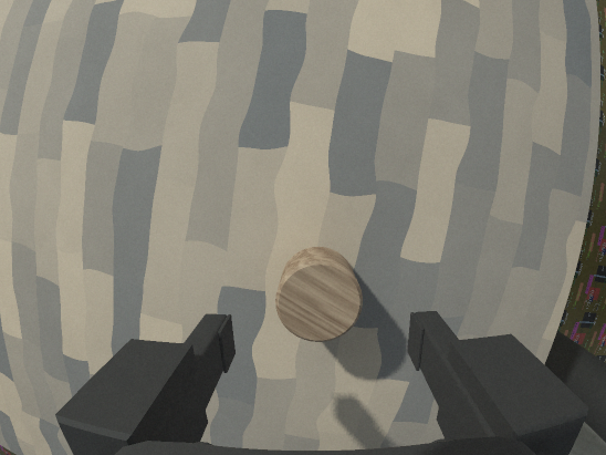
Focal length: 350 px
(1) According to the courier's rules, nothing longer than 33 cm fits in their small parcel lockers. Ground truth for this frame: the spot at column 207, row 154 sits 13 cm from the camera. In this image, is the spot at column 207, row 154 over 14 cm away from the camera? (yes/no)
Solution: No.
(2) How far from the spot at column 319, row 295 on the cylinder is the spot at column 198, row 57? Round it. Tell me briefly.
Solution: Straight line: 10 cm.
